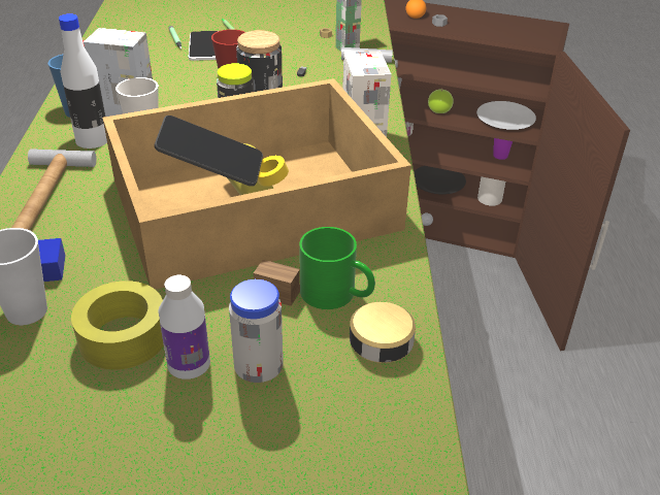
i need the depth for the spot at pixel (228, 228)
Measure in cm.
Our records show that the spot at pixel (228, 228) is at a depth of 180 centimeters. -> According to the information above, 180cm.
